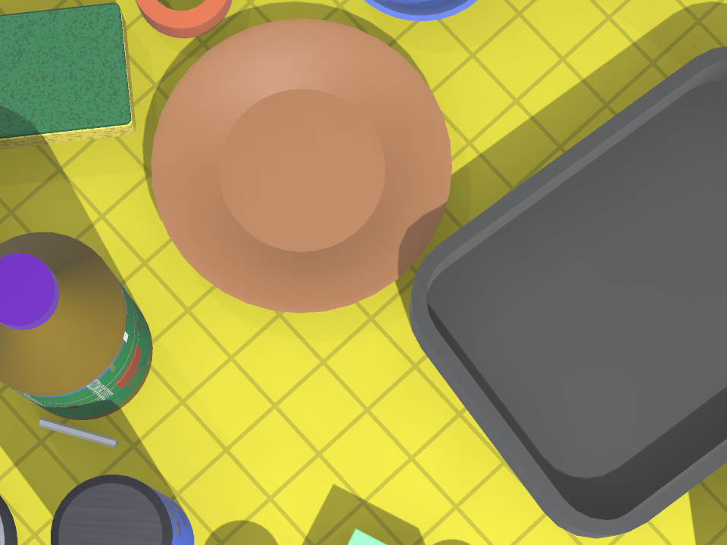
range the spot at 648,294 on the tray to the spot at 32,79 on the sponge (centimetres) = 32.6
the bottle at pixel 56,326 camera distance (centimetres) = 88.2
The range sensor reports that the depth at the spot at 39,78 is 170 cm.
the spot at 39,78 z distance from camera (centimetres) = 170
